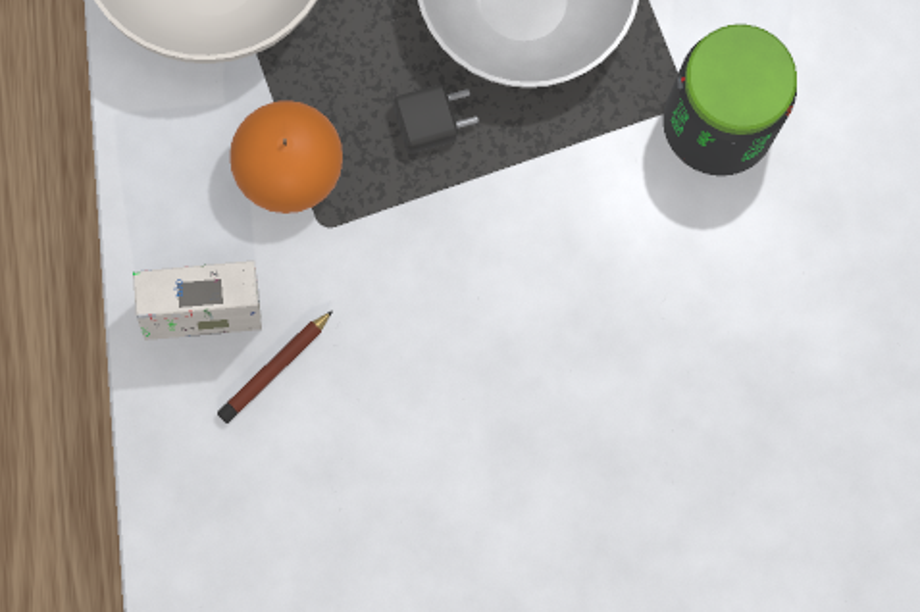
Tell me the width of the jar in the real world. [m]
0.07
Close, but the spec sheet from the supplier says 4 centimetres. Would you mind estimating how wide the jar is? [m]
0.04
